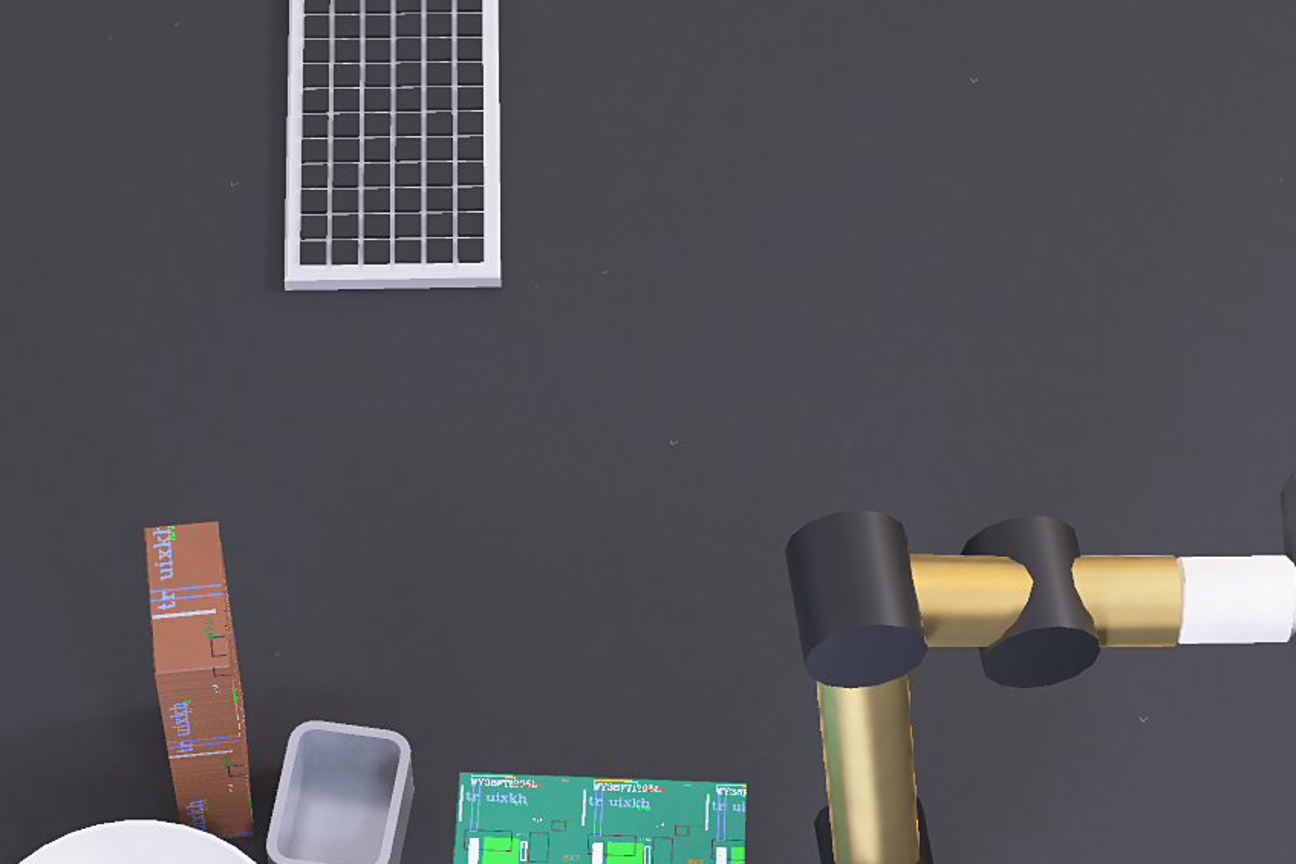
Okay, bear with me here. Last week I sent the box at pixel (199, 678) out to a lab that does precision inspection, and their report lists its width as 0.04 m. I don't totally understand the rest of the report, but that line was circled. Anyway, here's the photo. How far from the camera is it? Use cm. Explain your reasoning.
Actual span = 4.0 cm (given)
Opposite edges: (158, 687), (240, 676)
Apparent span = sqrt((240 - 158)^2 + (687 - 676)^2) = 83 px
Focal length: about 4650 px
Depth = focal length * actual span / apparent span = 4650 * 4.0 / 83 = 224.1 cm
